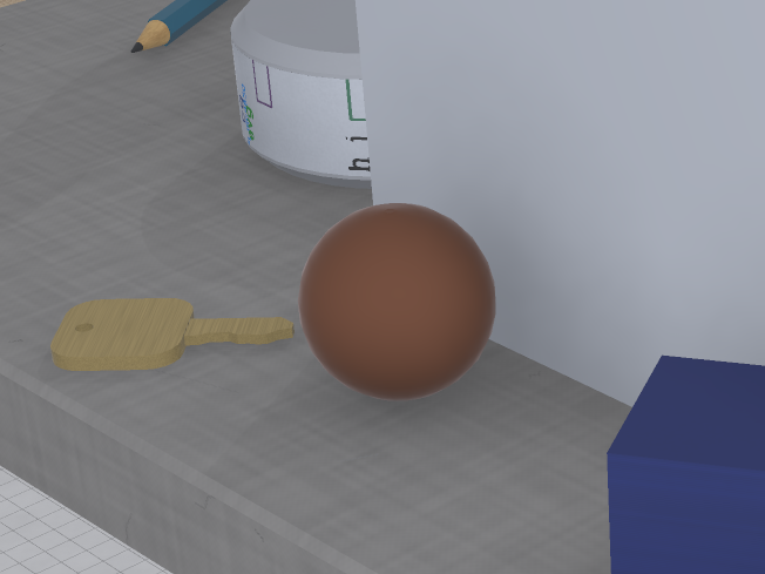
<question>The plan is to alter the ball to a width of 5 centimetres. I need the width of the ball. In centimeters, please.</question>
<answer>3.9 centimetres</answer>
